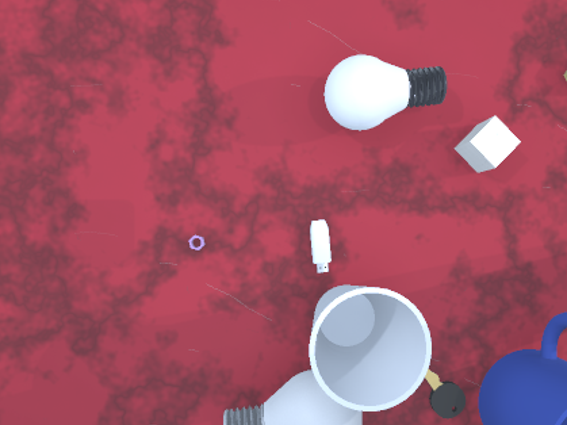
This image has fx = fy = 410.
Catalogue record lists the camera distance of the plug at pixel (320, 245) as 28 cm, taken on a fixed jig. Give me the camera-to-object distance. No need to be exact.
28 cm.
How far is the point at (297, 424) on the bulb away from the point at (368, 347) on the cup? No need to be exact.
7 cm.
